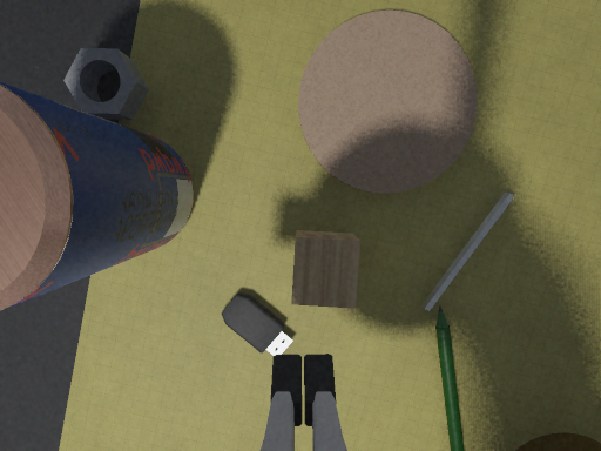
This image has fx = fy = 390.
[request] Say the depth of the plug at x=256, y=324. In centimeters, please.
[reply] The plug at x=256, y=324 sits about 21.8 cm away.
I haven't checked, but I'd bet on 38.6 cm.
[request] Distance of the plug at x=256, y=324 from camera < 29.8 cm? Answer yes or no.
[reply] Yes.
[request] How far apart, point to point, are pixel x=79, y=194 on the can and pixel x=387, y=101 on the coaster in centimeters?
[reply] The distance is about 16 cm.
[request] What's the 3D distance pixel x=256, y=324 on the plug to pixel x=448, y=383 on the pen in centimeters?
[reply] Looks like 11.4 cm.
